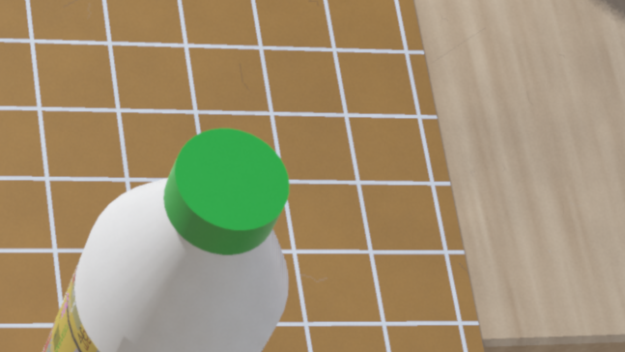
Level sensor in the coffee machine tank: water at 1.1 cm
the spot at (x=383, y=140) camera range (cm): 82.7
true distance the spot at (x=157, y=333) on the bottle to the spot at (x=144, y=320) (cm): 0.5
